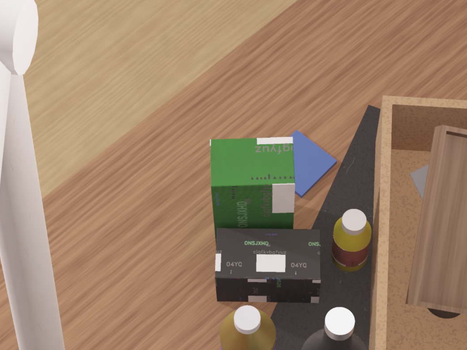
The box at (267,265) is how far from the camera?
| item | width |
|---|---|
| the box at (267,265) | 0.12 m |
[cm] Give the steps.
Real size = 12.0 cm, as given
Endpoints: (215, 264), (320, 266)
Size in the image = sqrt((320 - 215)**2 + (266 - 264)**2) = 105 px
Focal length ~ 1240 px
Distance = focal length * real size / size in the image = 1240 * 12.0 / 105 = 141.7 cm
